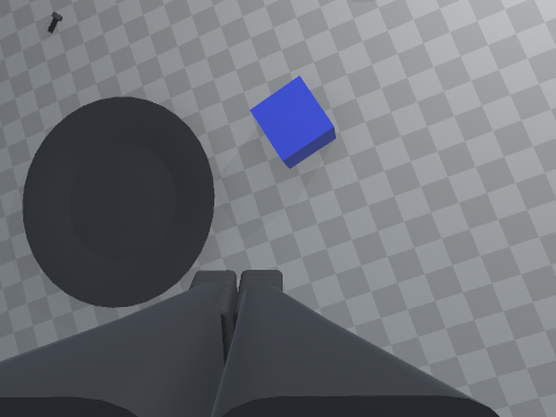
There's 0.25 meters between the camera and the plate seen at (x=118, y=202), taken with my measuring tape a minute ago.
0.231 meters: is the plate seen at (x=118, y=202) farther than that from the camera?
Yes
